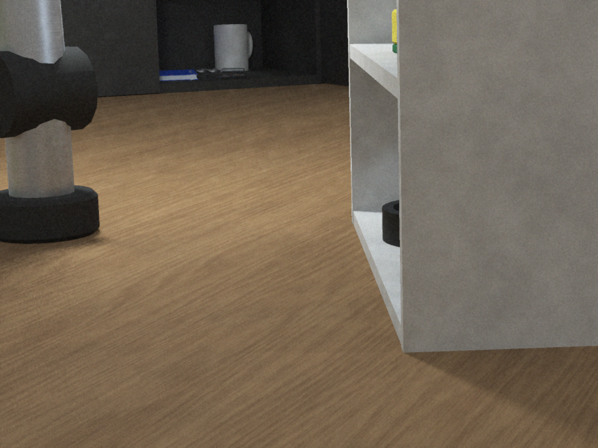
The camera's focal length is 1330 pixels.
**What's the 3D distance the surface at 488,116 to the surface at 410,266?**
9.1 cm.

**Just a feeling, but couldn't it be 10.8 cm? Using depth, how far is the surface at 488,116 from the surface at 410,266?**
9.1 cm.

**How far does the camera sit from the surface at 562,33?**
70.6 cm.

